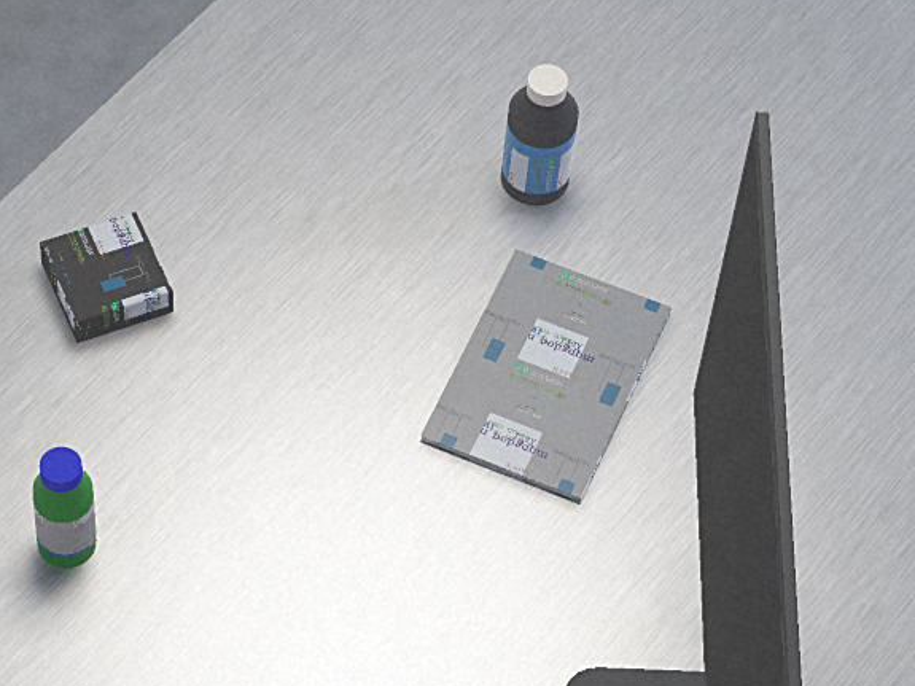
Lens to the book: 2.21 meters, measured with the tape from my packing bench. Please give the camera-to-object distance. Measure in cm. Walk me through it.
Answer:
Depth = 221.0 cm (from the question)
There's nothing to calculate: the depth is 221.0 cm.
